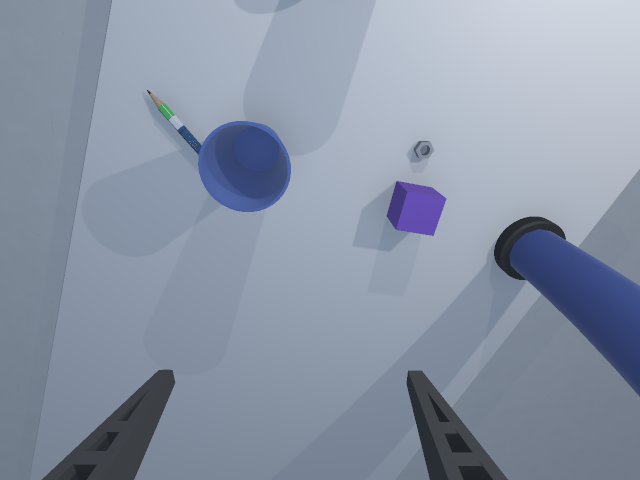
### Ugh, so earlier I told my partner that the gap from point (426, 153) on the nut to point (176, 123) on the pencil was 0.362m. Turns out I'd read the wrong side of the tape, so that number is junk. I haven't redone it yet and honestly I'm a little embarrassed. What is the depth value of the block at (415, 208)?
Around 0.406m.

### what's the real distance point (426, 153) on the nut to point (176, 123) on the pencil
It's about 0.292m.

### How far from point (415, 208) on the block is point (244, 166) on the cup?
About 0.208m, straight-line.

